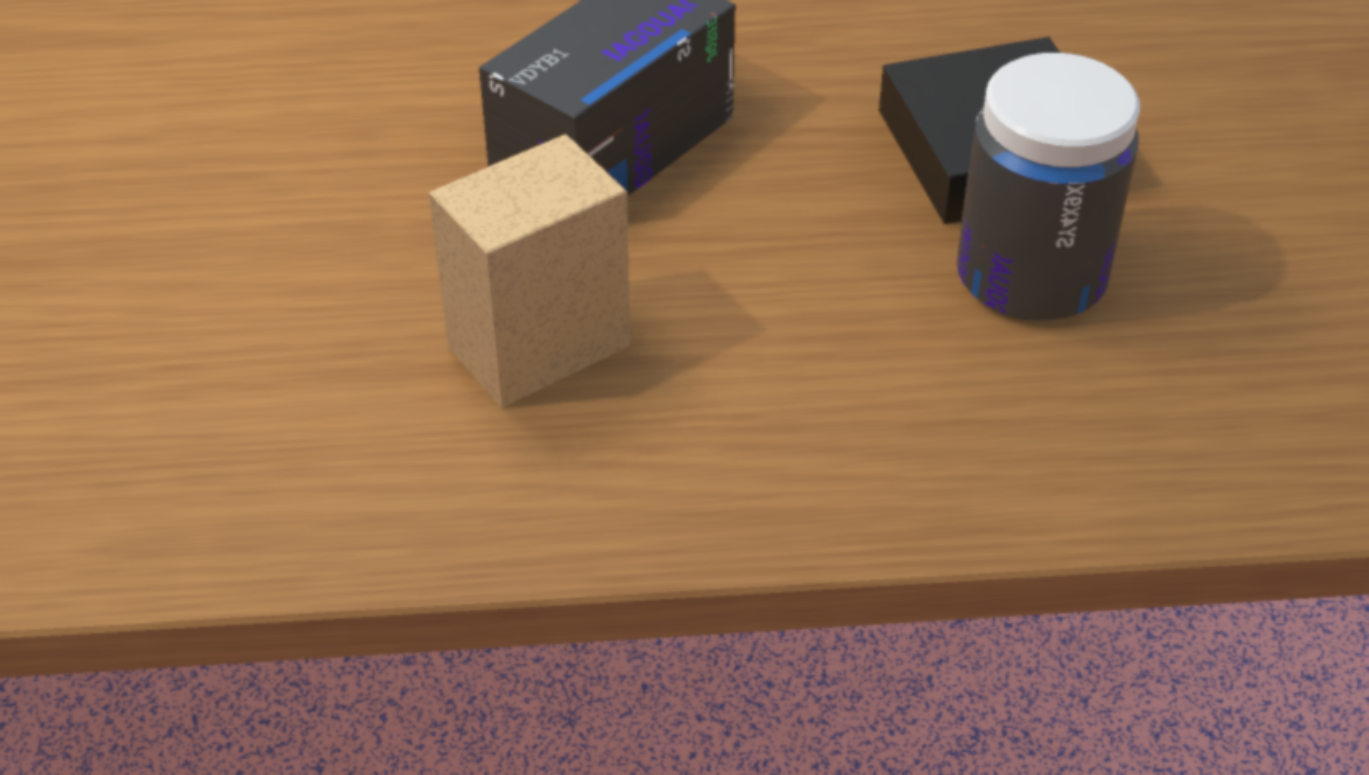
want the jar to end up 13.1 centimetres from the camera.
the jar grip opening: 7 centimetres
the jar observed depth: 81.7 centimetres
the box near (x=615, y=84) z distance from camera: 89 centimetres
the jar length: 12.1 centimetres
